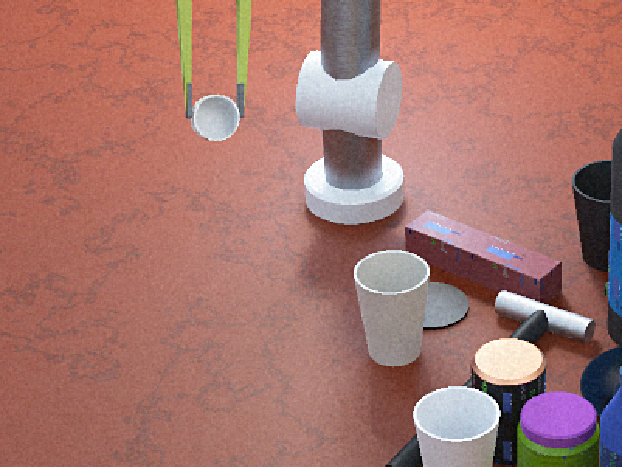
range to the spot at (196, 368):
2.3 m
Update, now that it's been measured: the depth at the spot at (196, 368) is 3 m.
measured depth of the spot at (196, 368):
3 m
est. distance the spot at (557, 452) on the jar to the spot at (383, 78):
0.8 m
